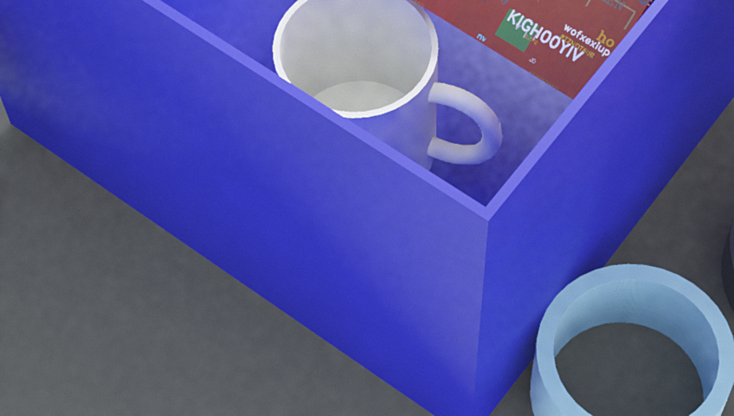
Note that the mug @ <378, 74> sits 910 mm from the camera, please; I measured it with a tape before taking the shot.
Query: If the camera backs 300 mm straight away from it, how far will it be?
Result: 1210 mm
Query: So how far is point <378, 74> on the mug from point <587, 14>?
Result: ~148 mm
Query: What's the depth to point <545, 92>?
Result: ~917 mm
